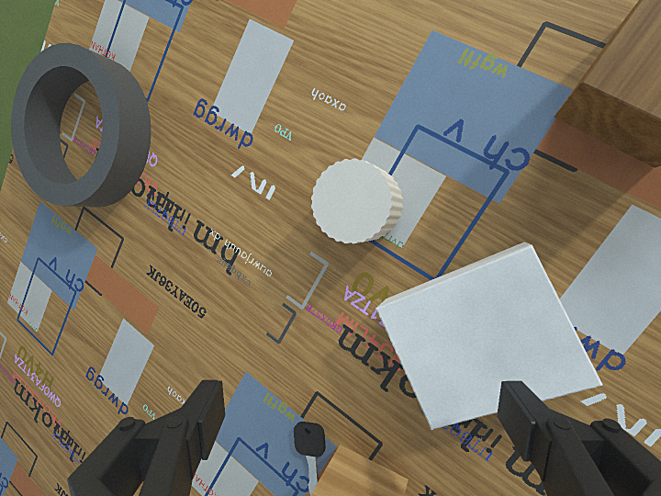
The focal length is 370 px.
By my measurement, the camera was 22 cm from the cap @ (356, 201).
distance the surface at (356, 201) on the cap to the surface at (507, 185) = 9 cm.
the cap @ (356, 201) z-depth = 22 cm.
